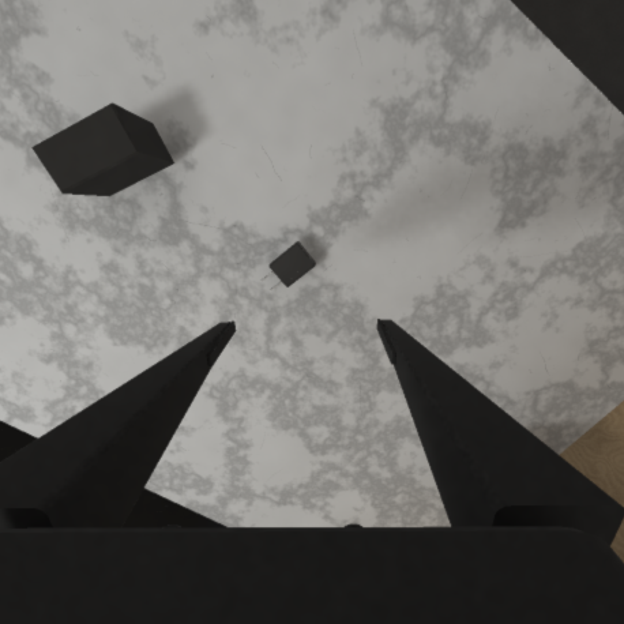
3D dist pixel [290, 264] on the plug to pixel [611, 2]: 128.1 centimeters
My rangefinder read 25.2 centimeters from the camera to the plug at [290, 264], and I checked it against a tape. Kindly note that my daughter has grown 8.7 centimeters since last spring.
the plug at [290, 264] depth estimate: 25.2 centimeters
